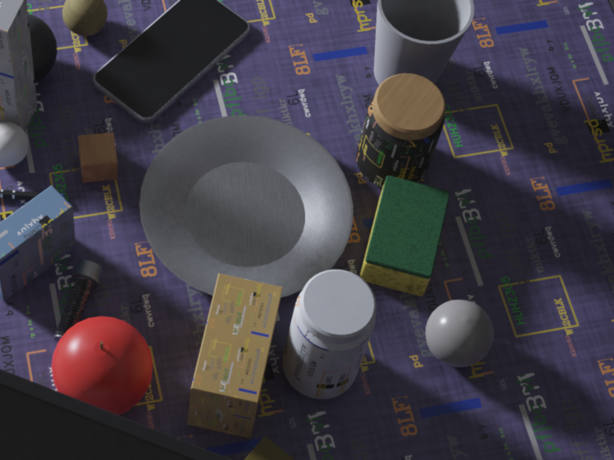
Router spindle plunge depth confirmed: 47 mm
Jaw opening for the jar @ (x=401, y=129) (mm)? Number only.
65

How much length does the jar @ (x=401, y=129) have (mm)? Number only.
109

